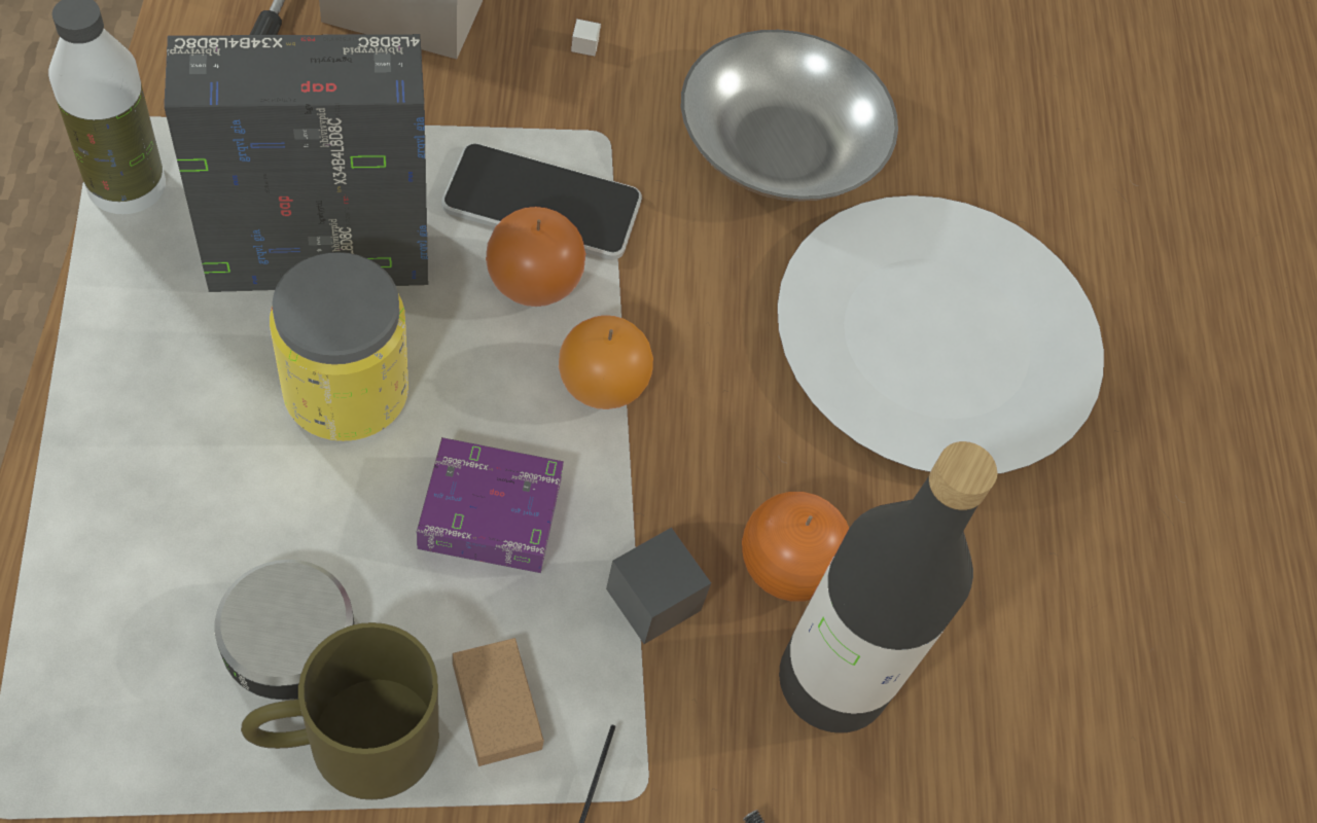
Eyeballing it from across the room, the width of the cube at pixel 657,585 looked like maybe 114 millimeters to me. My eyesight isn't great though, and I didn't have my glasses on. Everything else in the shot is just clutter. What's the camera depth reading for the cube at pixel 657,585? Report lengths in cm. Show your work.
Actual size ≈ 5.9 cm
Endpoints: (621, 609), (693, 560)
Apparent size = sqrt((693 - 621)^2 + (609 - 560)^2) = 87 px
Focal length ≈ 1500 px
Depth = focal length * actual size / apparent size = 1500 * 5.9 / 87 = 101.7 cm
